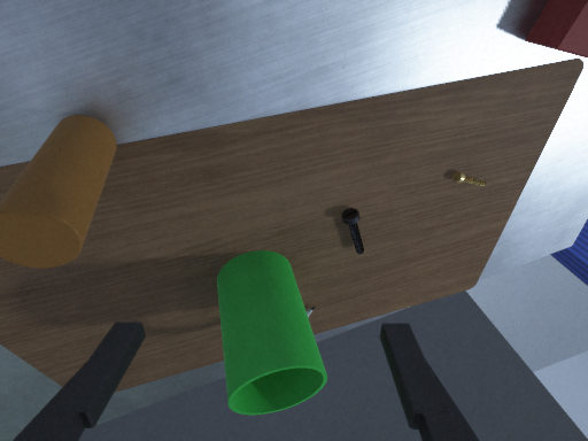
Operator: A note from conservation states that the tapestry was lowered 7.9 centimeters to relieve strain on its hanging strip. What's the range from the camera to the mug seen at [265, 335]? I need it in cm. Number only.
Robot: 21.8
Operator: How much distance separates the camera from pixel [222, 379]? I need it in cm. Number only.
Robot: 78.1
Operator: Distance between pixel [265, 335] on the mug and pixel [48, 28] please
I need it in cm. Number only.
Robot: 20.9
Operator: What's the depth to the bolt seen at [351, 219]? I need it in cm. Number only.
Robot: 26.5
